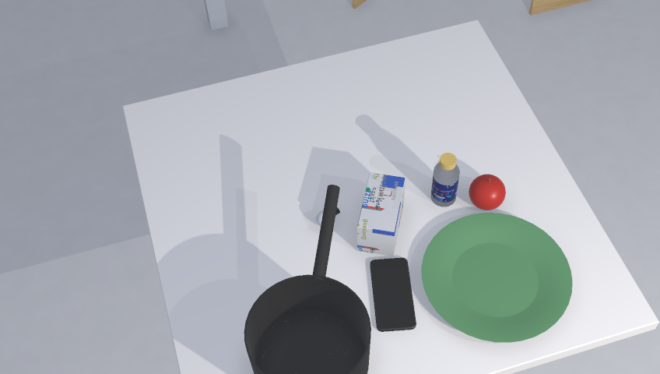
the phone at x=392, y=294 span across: 0.07 m
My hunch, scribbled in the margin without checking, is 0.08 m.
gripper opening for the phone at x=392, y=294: 0.07 m
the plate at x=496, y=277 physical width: 0.26 m
